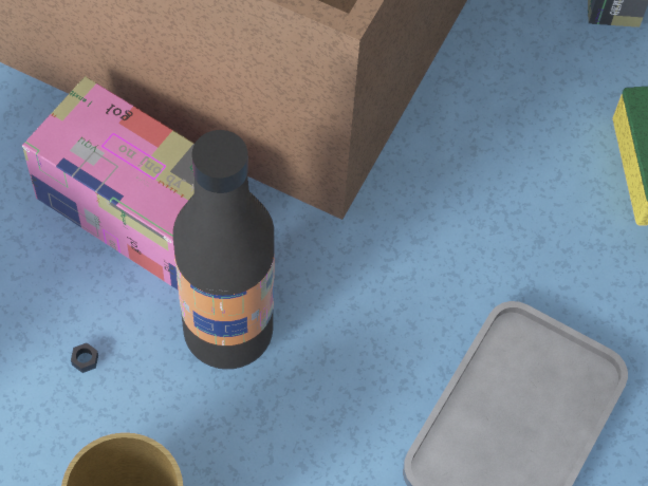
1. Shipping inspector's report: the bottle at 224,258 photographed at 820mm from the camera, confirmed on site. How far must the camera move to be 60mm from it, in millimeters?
760
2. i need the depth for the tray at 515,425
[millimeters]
929
